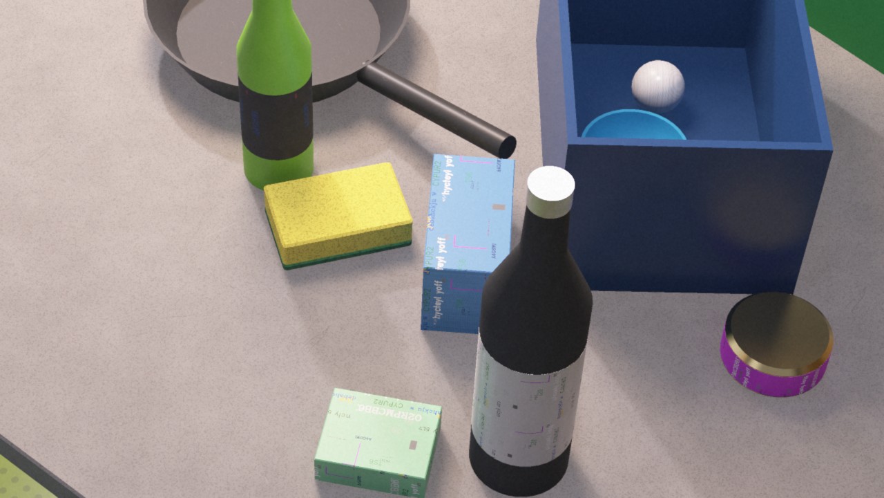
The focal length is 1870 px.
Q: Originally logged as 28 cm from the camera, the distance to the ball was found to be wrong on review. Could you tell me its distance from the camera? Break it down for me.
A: Actual span ~ 4.5 cm
Endpoints: (632, 87), (684, 87)
Apparent span = 684 - 632 = 52 px
Distance from the camera = focal length * actual span / apparent span = 1870 * 4.5 / 52 = 161.8 cm
